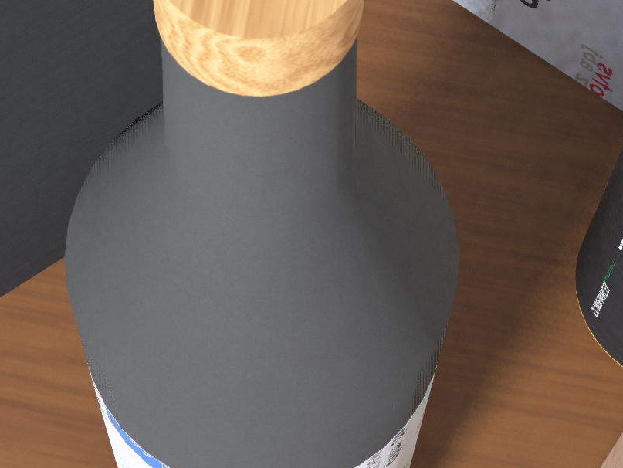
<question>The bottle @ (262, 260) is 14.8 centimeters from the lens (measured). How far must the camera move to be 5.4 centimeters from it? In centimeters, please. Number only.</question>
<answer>9.4</answer>
